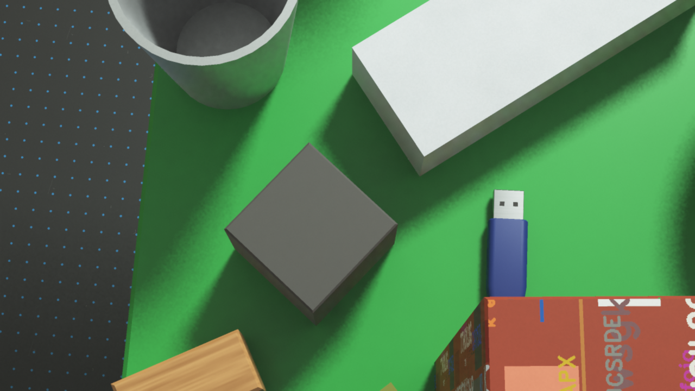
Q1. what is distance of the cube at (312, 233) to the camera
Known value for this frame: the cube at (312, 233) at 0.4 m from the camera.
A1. The camera is 0.4 m from the cube at (312, 233).

